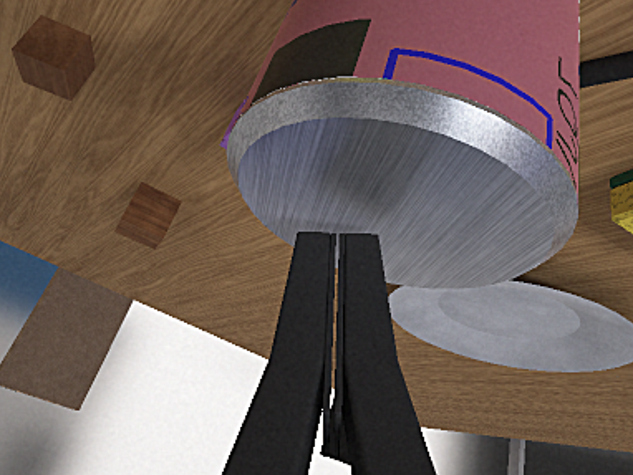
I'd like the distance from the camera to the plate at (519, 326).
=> 41.9 centimetres.
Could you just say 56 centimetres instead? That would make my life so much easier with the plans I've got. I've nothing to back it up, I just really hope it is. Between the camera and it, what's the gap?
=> 41.9 centimetres.
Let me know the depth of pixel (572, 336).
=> 40.4 centimetres.
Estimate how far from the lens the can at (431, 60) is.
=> 7.7 centimetres.
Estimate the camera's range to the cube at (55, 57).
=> 23.7 centimetres.
